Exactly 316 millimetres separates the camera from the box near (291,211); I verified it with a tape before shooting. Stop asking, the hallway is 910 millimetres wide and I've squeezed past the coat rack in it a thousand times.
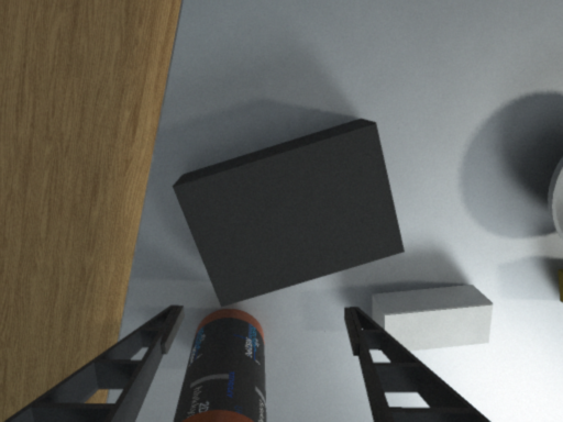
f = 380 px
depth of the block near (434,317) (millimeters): 365
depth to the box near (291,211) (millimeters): 316
